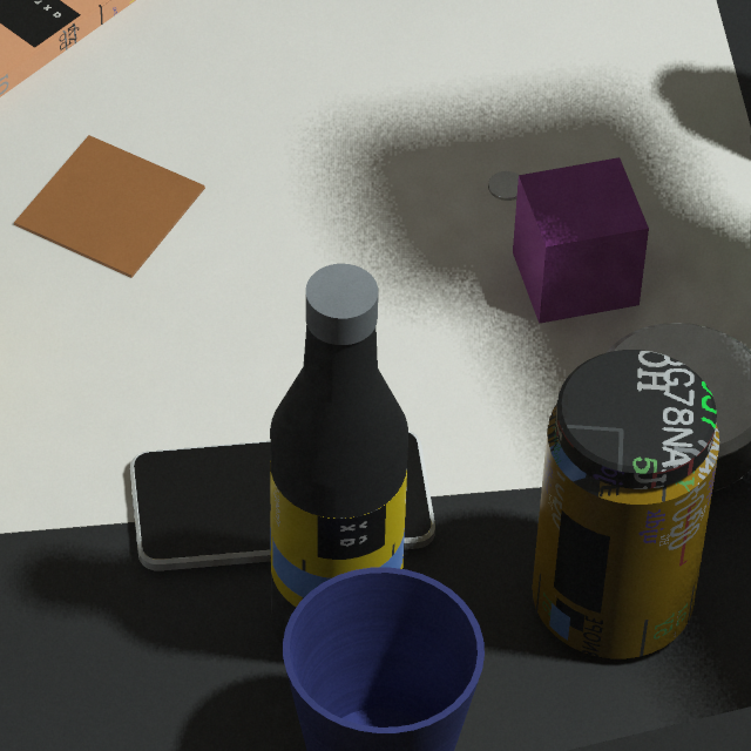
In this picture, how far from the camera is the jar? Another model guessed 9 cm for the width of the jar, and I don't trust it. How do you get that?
Physical size ≈ 7.3 cm
Endpoints: (542, 492), (708, 516)
Size in the image = √((708 - 542)² + (516 - 492)²) = 168 px
Focal length ≈ 3350 px
Distance from the camera = focal length · physical size / size in the image = 3350 · 7.3 / 168 = 145.6 cm
